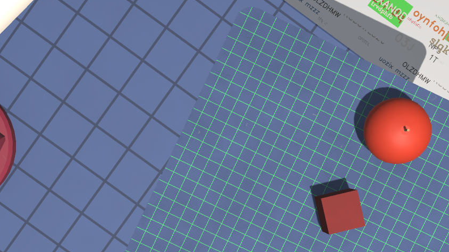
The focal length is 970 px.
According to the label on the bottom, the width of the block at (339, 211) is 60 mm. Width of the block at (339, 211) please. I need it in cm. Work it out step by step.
Real size = 6.0 cm, as given
So the width is 6.0 cm.
